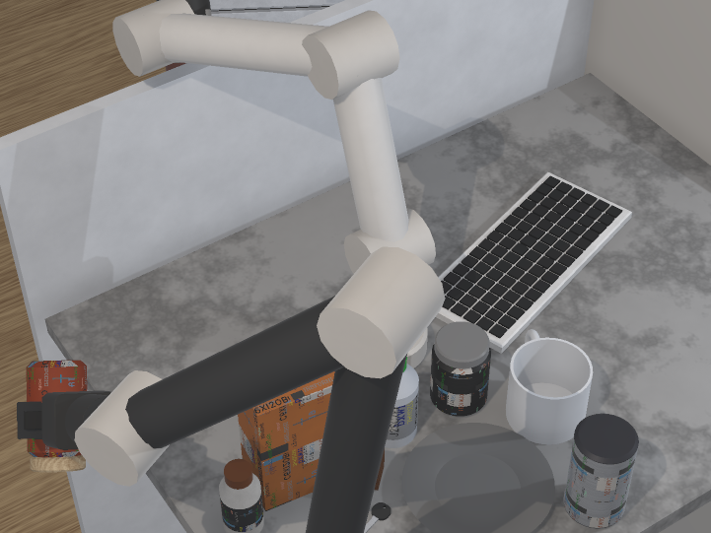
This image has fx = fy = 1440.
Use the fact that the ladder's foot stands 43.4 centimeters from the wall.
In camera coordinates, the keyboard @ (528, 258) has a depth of 183 centimeters.
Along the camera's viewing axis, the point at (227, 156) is 182.3 centimeters out.
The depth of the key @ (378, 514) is 157.1 centimeters.
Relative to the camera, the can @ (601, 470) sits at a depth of 148.5 centimeters.
